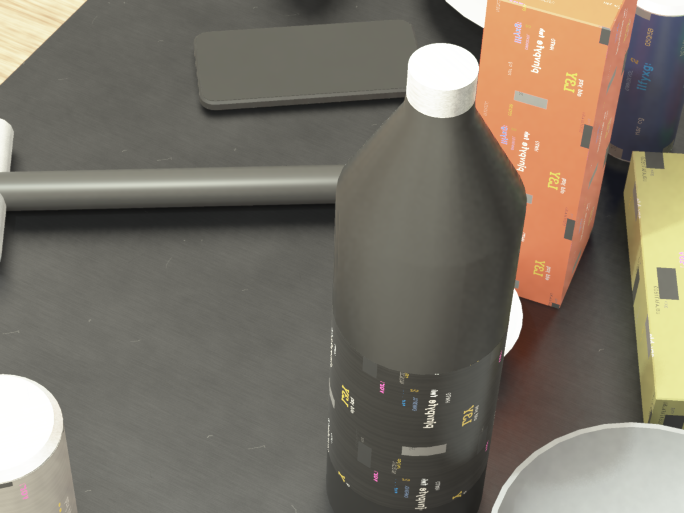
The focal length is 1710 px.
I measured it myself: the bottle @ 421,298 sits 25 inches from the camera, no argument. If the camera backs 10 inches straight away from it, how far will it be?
35 inches
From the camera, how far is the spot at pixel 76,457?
31.2 inches
